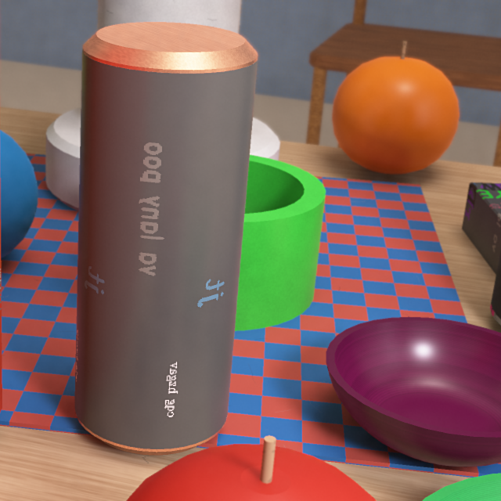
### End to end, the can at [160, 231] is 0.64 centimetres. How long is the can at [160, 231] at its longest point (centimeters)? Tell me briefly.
About 13.8 centimetres, going by the photo. Is 0.64 centimetres a typo?

